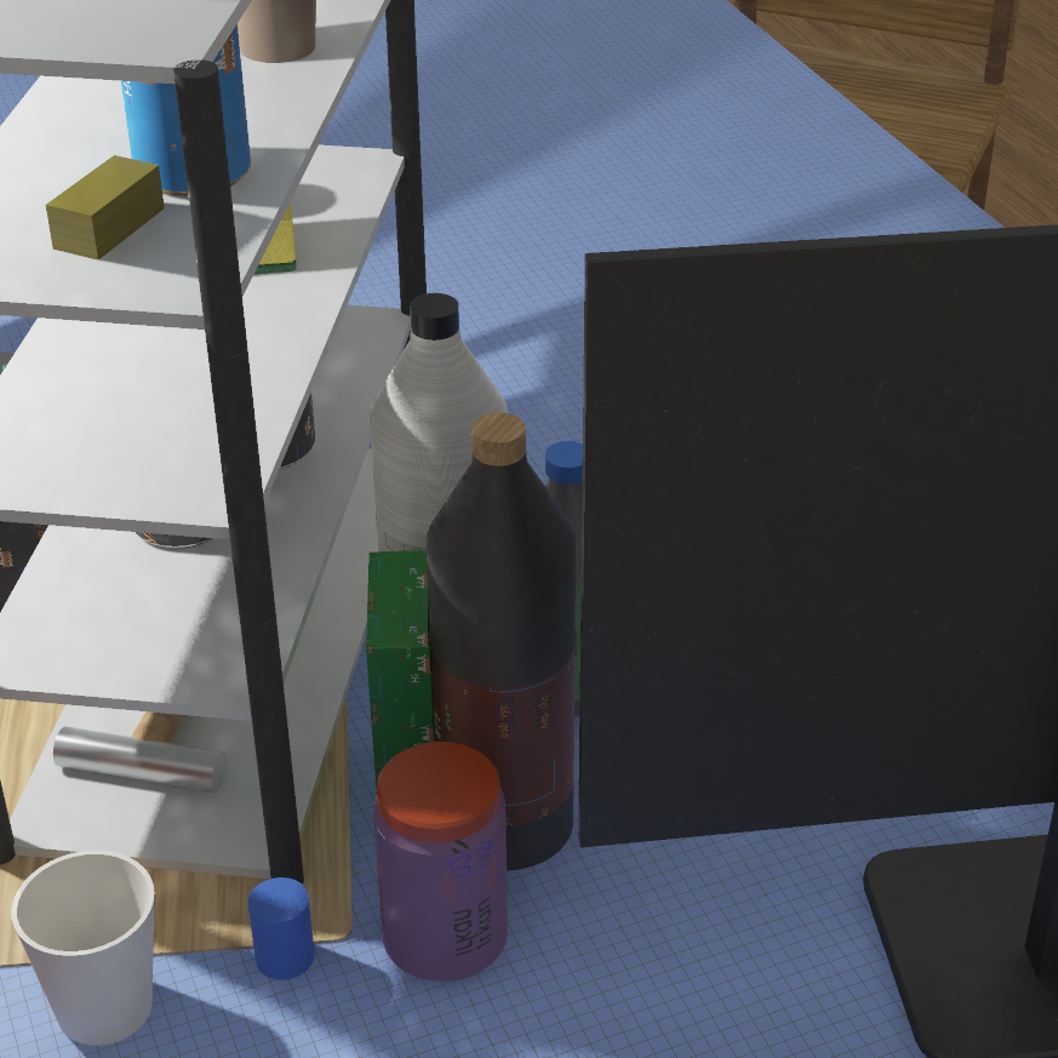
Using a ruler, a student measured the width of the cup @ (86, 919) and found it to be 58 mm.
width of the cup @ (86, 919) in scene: 58 mm.
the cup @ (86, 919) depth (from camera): 960 mm.
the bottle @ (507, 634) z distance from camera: 942 mm.
